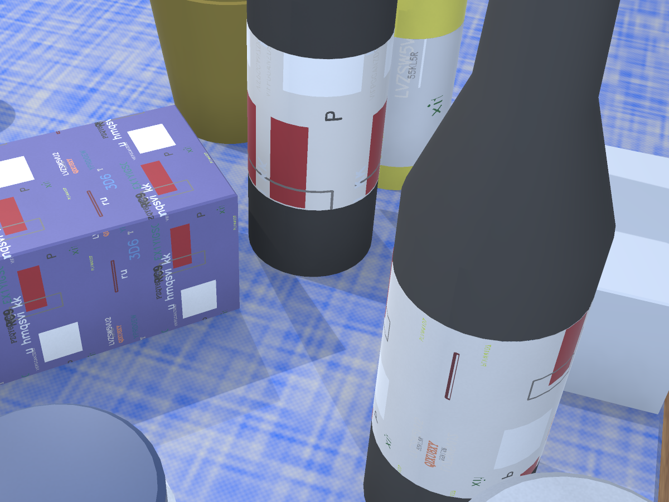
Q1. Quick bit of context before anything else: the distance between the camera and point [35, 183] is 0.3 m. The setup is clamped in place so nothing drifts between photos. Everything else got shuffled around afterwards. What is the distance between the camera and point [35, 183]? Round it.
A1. 0.3 m

